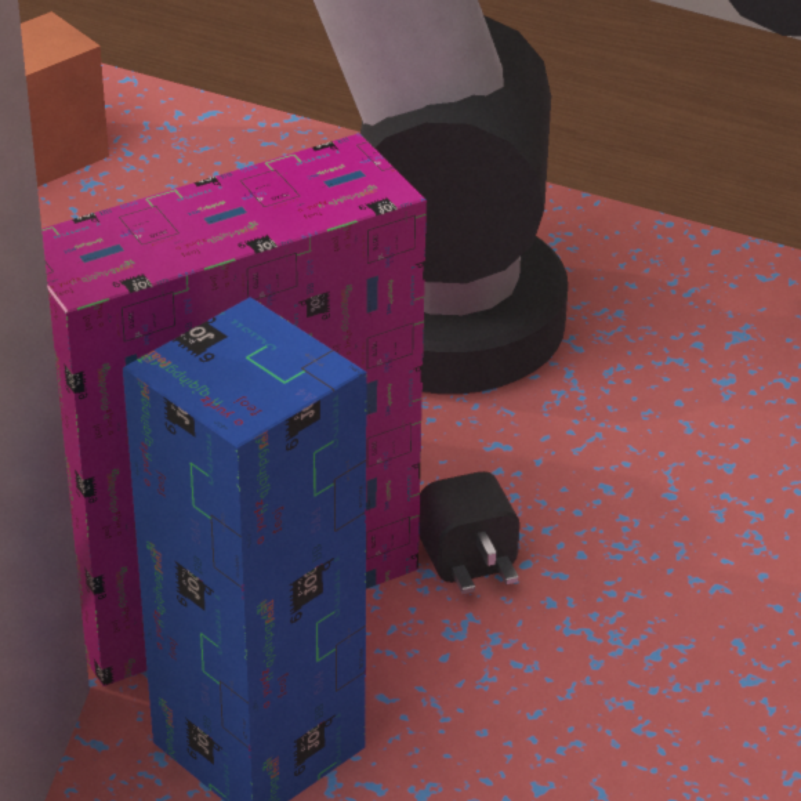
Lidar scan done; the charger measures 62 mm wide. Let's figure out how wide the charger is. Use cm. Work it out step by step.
Actual size = 6.2 cm (from the question)
Answer: 6.2 cm
